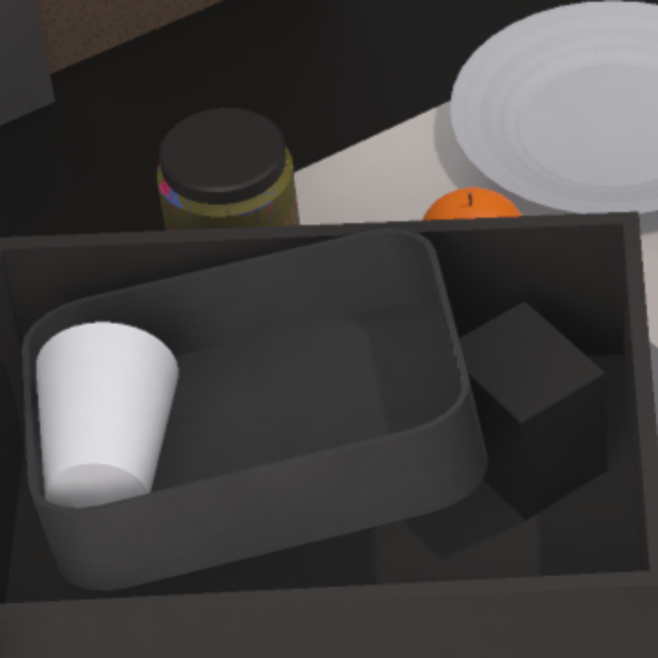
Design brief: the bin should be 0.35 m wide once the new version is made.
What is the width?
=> 0.26 m.
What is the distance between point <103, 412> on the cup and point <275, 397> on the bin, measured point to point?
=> 0.13 m.
